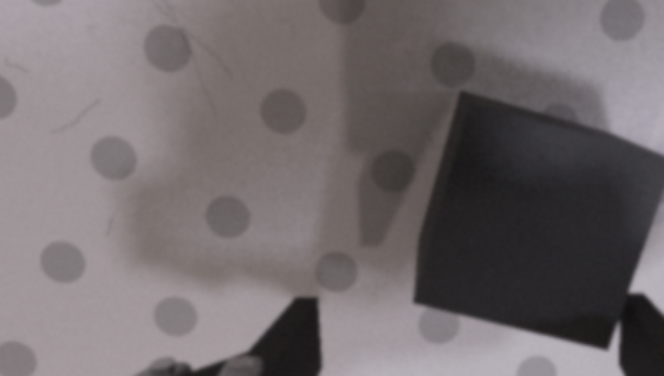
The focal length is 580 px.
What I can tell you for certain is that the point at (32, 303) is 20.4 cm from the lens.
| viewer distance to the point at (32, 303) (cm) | 20.4 |
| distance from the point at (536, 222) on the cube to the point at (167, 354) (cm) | 12.9 |
